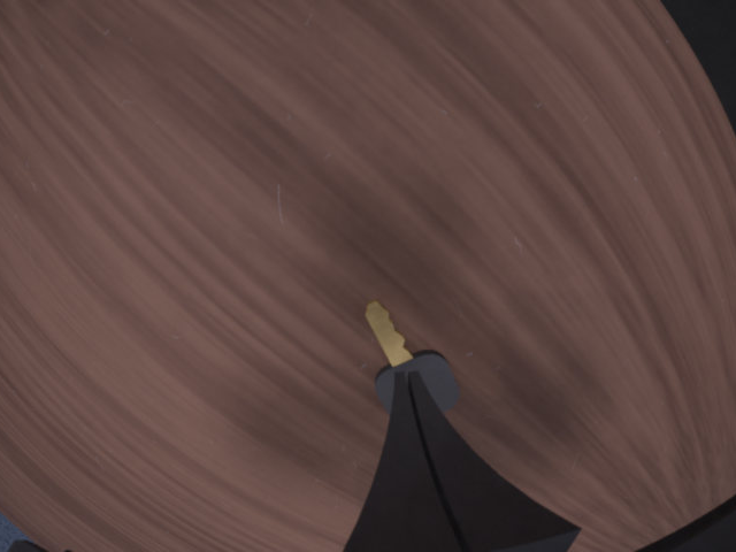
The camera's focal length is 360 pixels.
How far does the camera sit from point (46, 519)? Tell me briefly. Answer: The camera is 15.9 centimetres from point (46, 519).
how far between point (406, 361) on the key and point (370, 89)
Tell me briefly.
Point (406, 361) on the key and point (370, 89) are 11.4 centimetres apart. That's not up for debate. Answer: 11.4 centimetres, as you mentioned.
